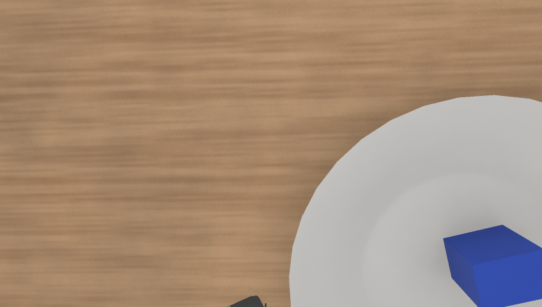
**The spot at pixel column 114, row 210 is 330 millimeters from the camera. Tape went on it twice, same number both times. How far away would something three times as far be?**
990 millimeters

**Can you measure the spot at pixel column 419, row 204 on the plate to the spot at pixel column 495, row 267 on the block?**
68 millimeters

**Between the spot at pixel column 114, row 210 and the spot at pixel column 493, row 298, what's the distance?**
295 millimeters

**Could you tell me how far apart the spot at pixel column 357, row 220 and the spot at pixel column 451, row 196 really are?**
77 millimeters

